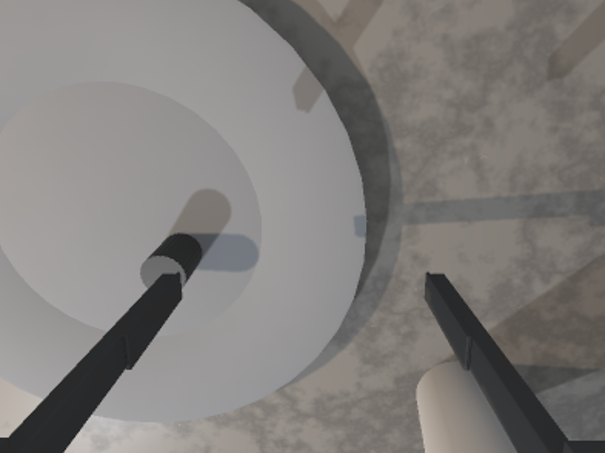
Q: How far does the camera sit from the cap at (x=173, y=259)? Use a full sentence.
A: The z-distance from the camera to the cap at (x=173, y=259) is 18 cm.
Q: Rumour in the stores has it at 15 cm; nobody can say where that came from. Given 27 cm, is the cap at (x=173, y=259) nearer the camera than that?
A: Yep.
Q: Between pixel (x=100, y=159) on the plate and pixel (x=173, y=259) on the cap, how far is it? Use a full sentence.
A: Pixel (x=173, y=259) on the cap and pixel (x=100, y=159) on the plate are 7 cm apart.
